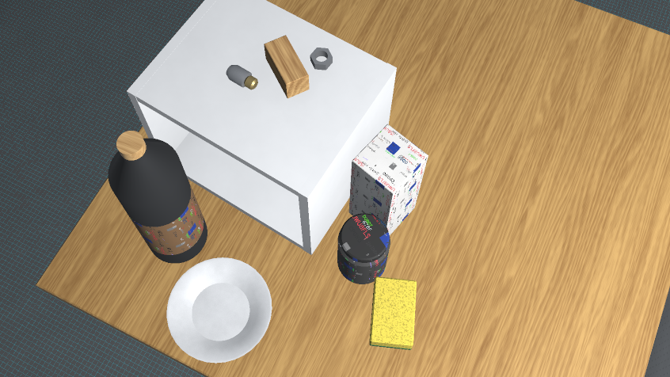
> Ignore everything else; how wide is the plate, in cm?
about 14.4 cm
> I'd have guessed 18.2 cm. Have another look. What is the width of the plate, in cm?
about 14.4 cm
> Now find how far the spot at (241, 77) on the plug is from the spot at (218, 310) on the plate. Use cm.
about 33.9 cm
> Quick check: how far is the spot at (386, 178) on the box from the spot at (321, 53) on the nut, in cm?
about 18.6 cm
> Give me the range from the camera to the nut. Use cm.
about 102.5 cm
